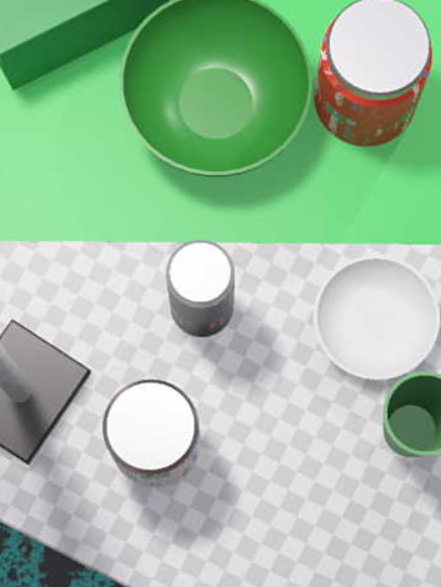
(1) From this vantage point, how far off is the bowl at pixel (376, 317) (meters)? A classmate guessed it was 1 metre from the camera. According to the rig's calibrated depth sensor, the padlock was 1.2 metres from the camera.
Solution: ~1.4 metres
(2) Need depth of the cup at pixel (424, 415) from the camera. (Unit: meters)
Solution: ~1.39 metres
